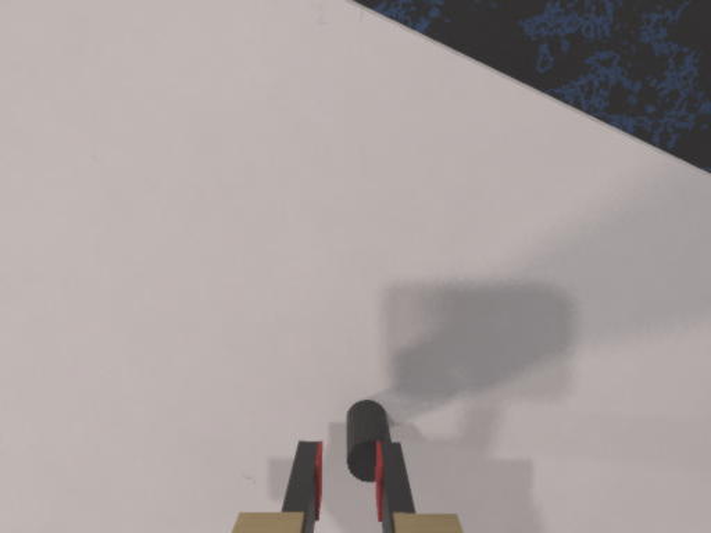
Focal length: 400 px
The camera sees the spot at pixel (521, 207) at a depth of 0.168 m.
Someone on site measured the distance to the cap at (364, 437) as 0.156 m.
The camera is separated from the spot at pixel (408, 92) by 0.157 m.
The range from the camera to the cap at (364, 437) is 0.156 m.
